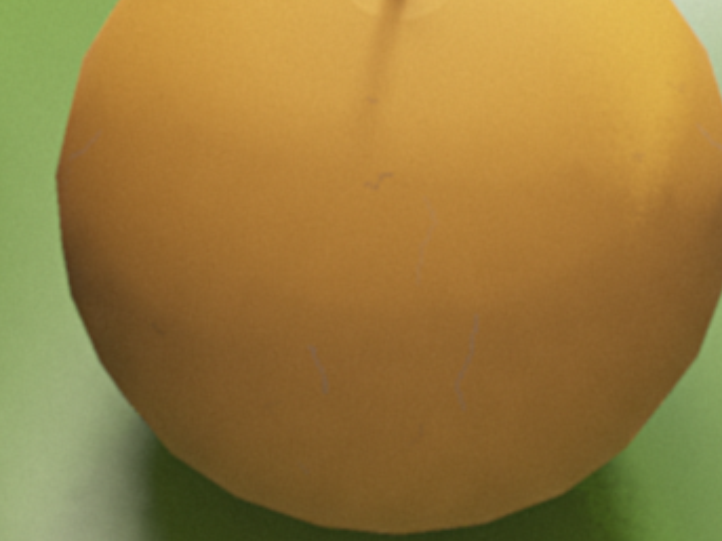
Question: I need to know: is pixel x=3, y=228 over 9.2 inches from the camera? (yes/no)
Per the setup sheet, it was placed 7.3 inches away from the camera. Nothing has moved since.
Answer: No

